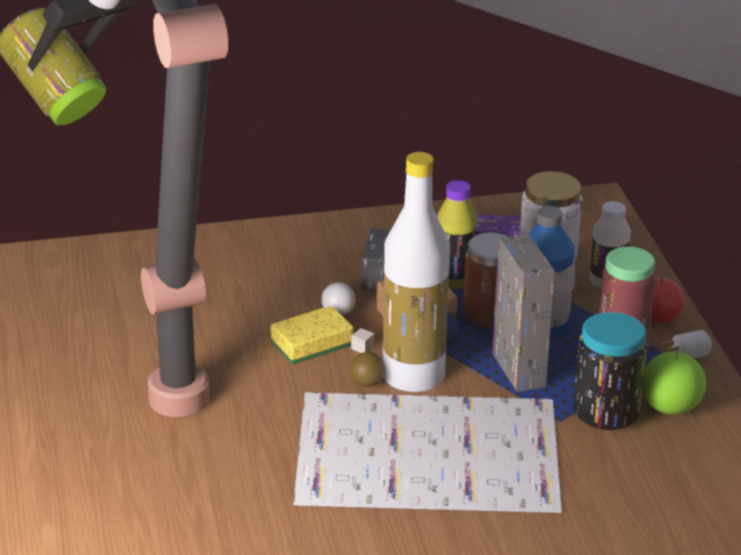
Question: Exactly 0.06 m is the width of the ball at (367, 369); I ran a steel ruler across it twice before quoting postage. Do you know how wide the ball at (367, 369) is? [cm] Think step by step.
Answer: Real size = 6.0 cm (given)
There's nothing to calculate: the width is 6.0 cm.
